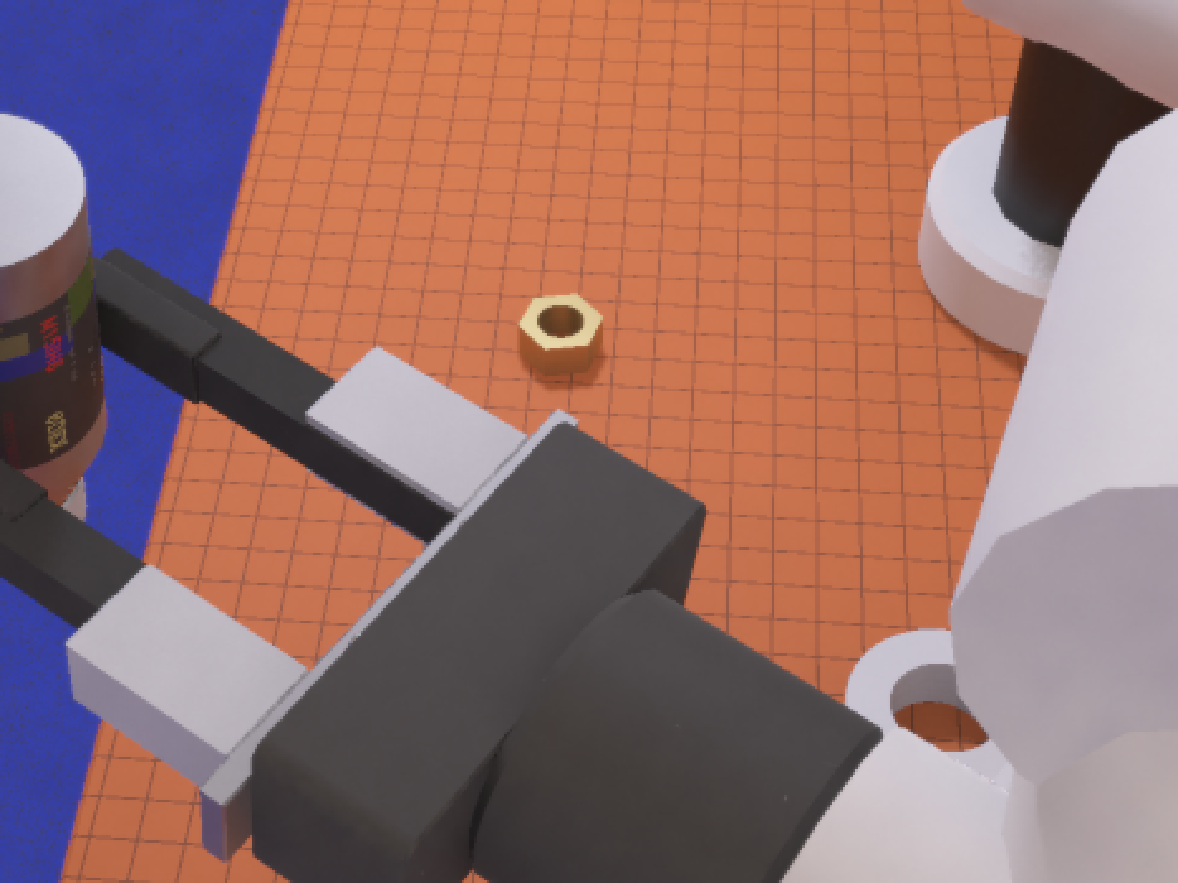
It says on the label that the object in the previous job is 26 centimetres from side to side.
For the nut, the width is 2.8 centimetres.
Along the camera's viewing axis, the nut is 77.7 centimetres out.
